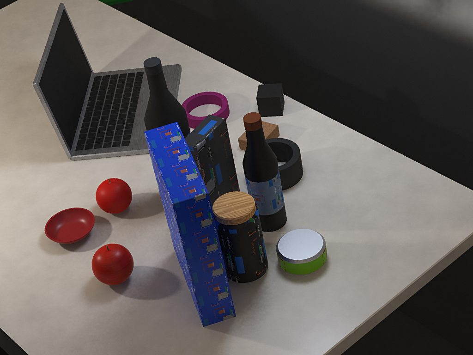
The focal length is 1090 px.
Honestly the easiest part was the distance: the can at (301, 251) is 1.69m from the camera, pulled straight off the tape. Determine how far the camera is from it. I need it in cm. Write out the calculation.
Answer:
Depth ≈ 169.0 cm (from the question)
There's nothing to calculate: the depth is 169.0 cm.
